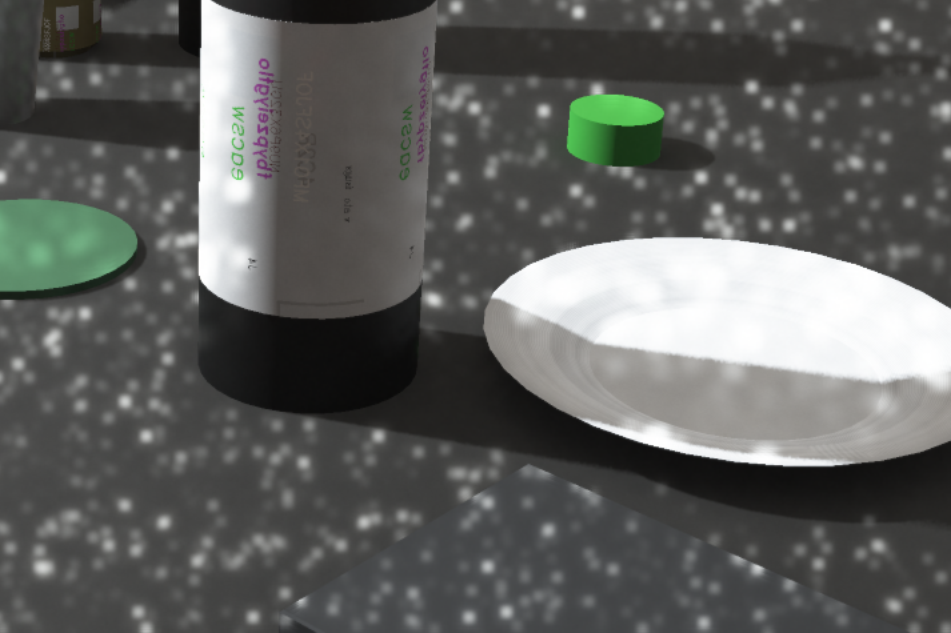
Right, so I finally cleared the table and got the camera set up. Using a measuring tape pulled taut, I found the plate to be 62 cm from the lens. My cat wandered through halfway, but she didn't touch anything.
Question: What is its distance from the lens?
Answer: 62 cm.

